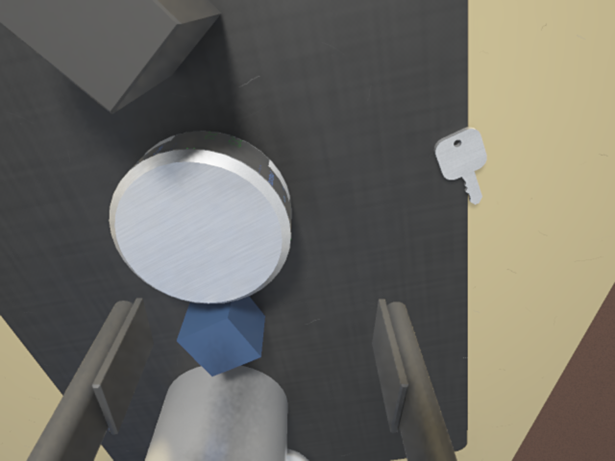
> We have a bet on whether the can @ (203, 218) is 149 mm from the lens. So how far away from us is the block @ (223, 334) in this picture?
Estimated at 222 mm.
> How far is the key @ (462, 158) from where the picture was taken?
The camera is 206 mm from the key @ (462, 158).
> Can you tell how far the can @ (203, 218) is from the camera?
184 mm.
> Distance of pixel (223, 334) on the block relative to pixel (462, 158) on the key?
Somewhere around 157 mm.
